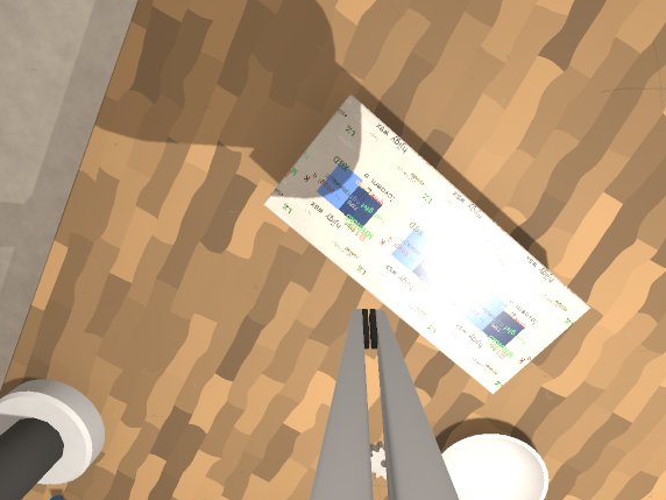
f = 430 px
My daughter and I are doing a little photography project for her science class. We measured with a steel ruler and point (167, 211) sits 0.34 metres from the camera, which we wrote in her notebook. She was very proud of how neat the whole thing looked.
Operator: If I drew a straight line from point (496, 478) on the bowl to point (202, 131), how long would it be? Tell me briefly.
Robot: I get 0.378 metres.
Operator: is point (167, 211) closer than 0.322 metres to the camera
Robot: No
